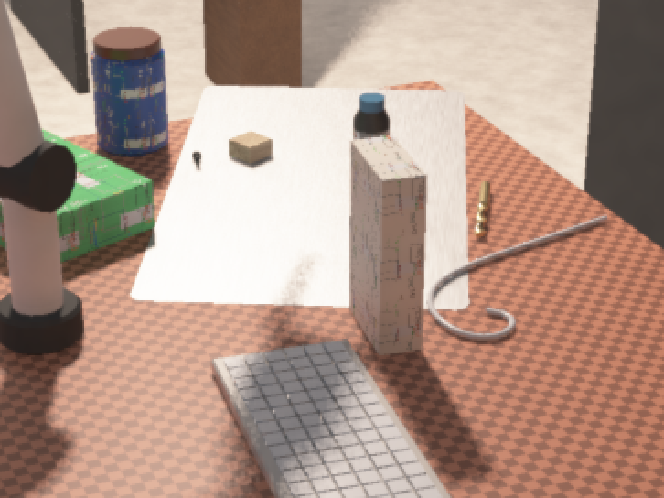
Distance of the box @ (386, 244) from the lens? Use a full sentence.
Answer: Measured from the camera, the box @ (386, 244) is 1.49 m away.
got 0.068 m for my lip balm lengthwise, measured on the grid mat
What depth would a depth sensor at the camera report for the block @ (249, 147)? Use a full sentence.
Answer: Seen from the camera, the block @ (249, 147) lies at a depth of 1.93 m.
